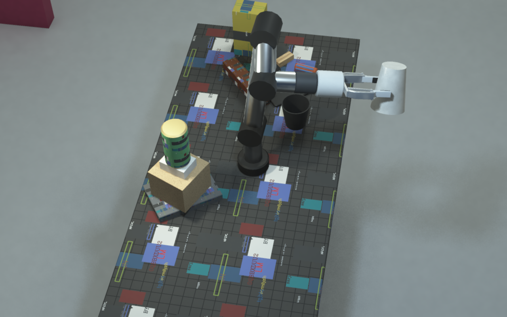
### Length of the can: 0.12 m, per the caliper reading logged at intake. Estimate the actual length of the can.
The stated value is 0.12 m.

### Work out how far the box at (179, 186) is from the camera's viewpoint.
That's 2.15 m.

